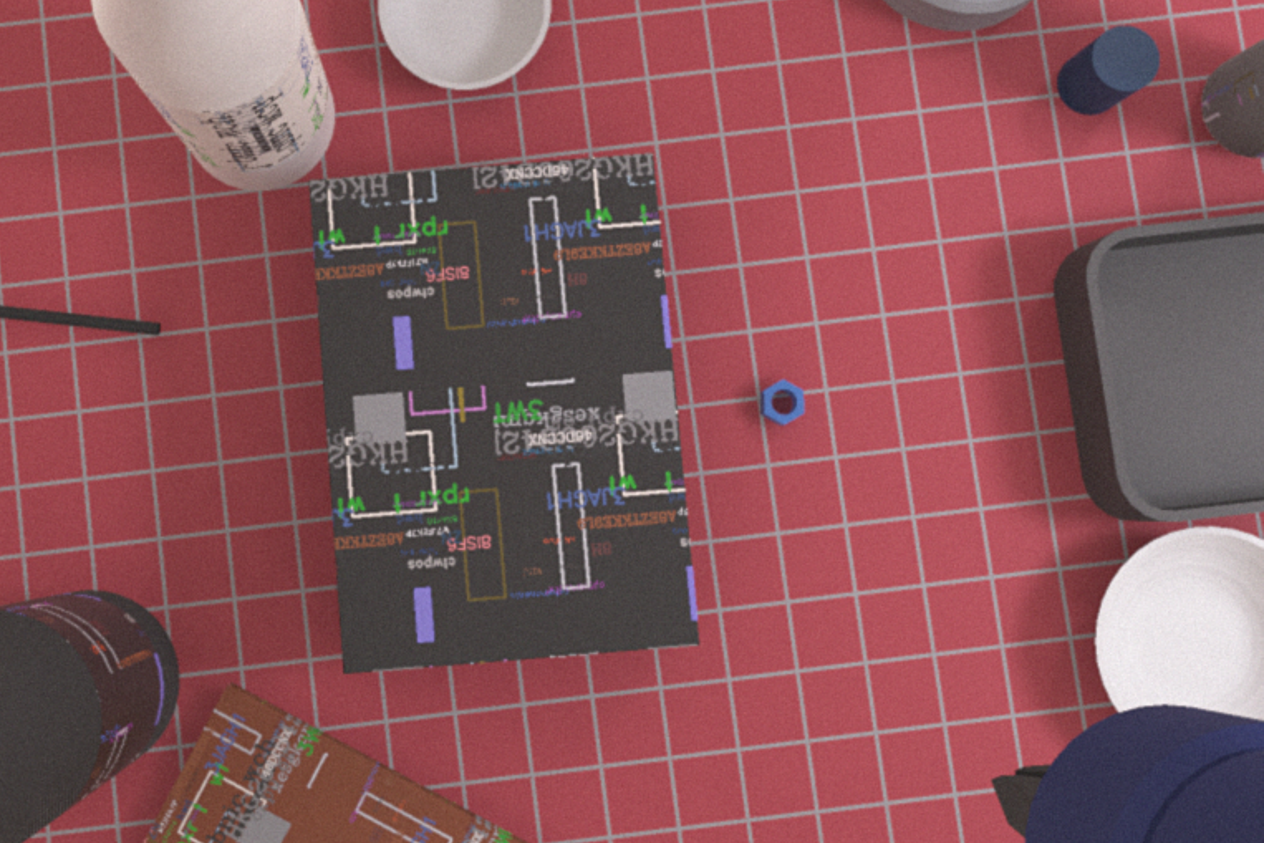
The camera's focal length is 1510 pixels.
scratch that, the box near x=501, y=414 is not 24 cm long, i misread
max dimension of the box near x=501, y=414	22.1 cm
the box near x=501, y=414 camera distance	68 cm
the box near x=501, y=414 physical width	15.7 cm
